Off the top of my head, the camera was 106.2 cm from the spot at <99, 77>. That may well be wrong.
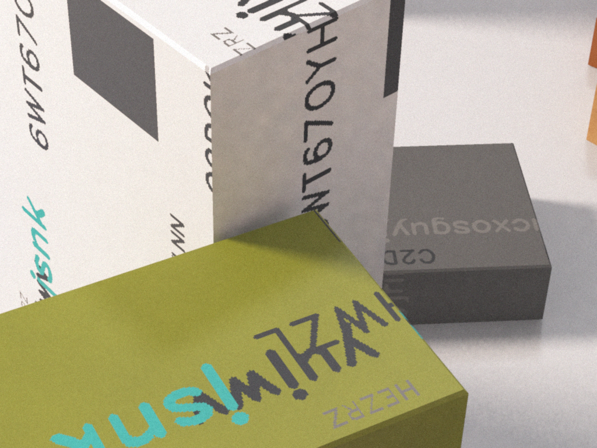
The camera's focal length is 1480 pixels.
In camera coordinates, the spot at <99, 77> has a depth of 33.4 cm.
